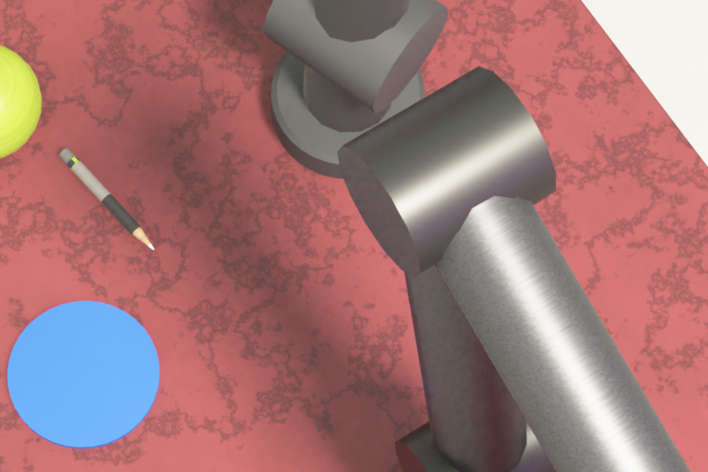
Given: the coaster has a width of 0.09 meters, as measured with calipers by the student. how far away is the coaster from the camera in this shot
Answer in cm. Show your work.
Real size ~ 9.0 cm (as stated)
Edges: (7, 374), (159, 374)
Apparent size = 159 - 7 = 152 px
Focal length ~ 2180 px
Distance from the camera = focal length * real size / apparent size = 2180 * 9.0 / 152 = 129.1 cm
